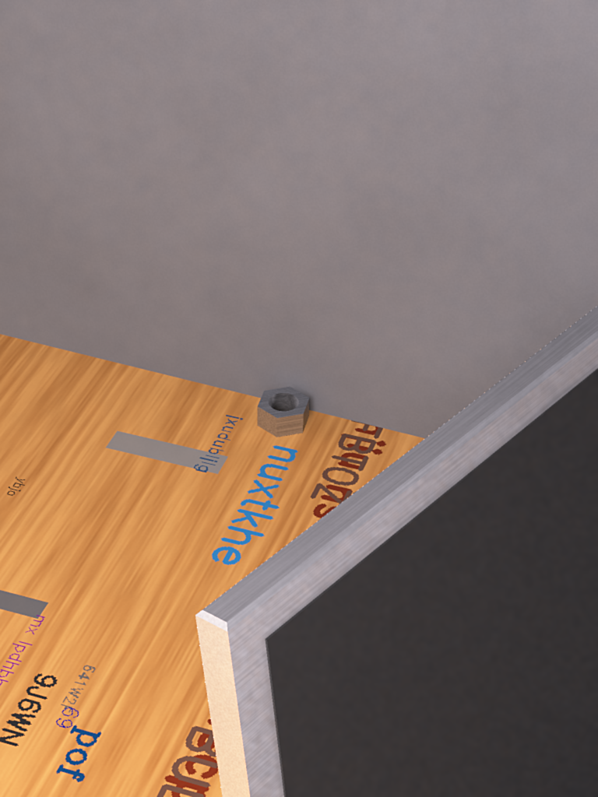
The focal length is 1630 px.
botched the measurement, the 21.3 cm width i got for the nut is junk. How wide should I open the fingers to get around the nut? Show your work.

Distance from the camera ≈ 66.4 cm
Edges: (258, 412), (308, 412)
Span in pixels = 308 - 258 = 50 px
Actual span = distance from the camera · span in pixels / focal length = 66.4 · 50 / 1630 = 2.0 cm
